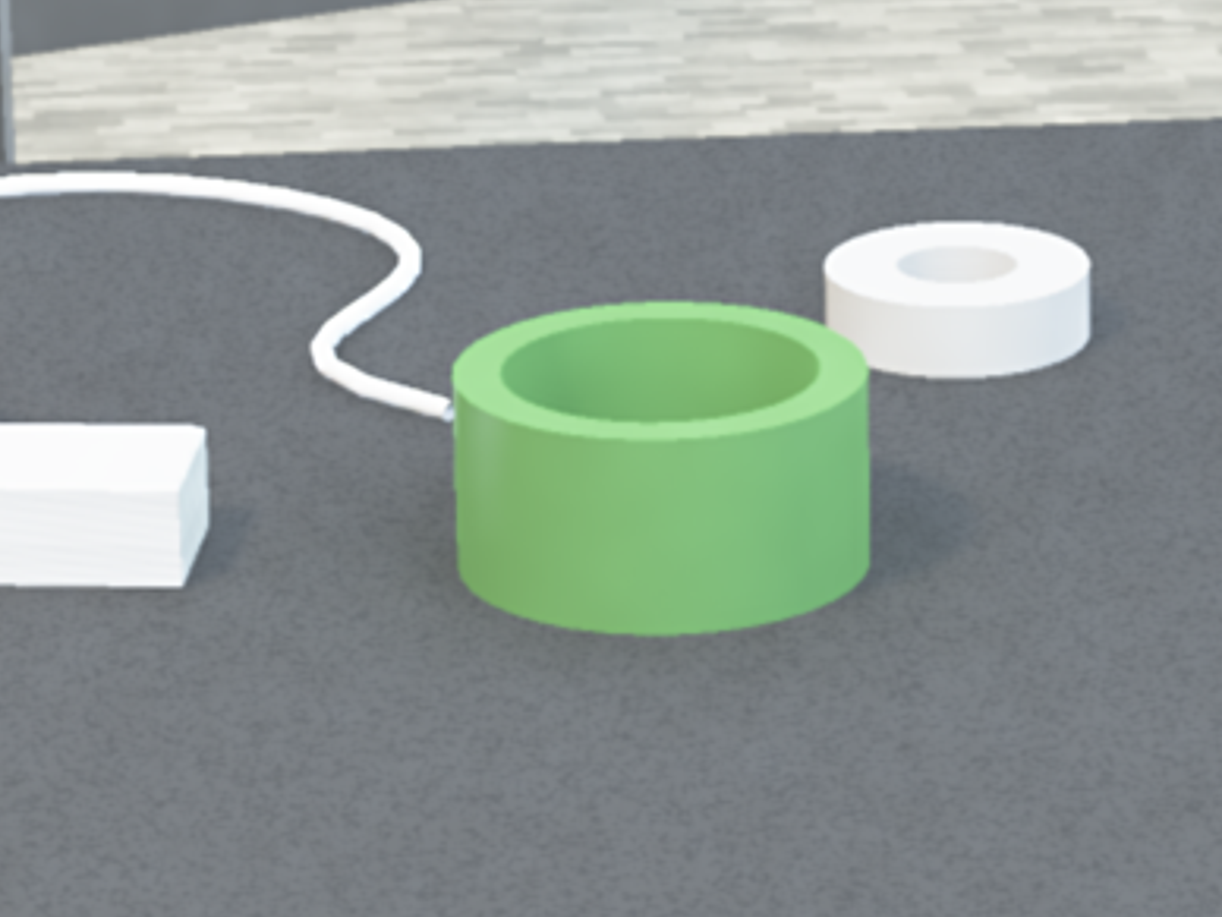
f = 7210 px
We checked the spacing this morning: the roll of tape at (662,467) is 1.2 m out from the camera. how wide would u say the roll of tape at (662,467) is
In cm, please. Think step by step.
Depth ~ 120.0 cm (given)
Edge pixels: (458, 467), (867, 467)
Size in pixels = 867 - 458 = 409 px
Physical size = depth * size in pixels / focal length = 120.0 * 409 / 7210 = 6.8 cm
